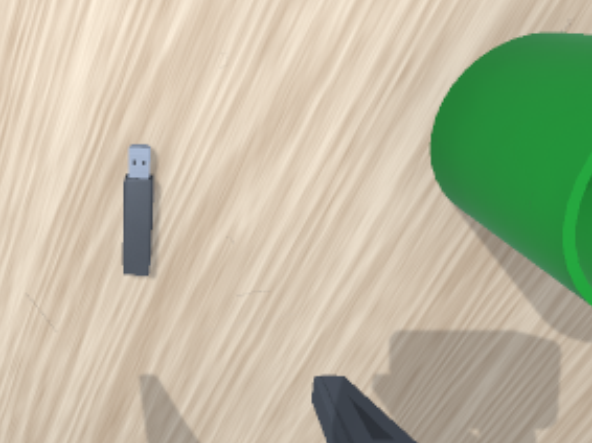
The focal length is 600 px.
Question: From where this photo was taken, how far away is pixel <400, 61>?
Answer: 0.239 metres

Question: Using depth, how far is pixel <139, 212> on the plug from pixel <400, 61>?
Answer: 0.112 metres

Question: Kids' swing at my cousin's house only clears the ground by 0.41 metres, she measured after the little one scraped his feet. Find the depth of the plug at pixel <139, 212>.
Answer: 0.23 metres

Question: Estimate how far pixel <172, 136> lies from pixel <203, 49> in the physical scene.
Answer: 0.034 metres

